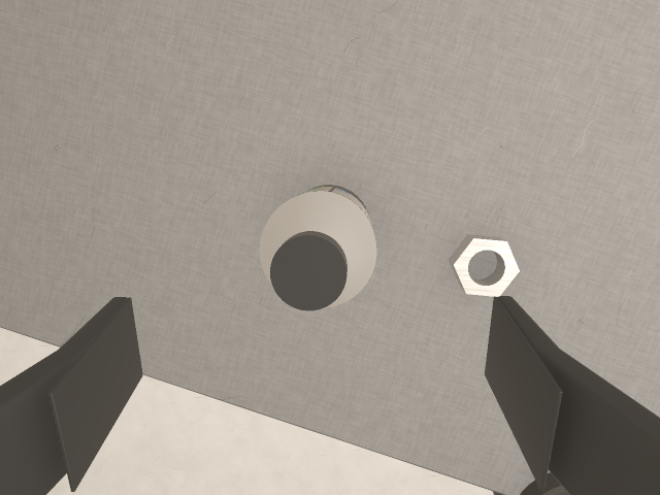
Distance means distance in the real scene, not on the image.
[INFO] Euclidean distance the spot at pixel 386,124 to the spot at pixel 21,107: 25.8 cm
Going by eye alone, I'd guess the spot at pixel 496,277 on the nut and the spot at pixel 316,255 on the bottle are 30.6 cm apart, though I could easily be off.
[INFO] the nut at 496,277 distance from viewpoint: 35.4 cm
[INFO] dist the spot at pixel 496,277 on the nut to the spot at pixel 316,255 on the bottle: 19.8 cm
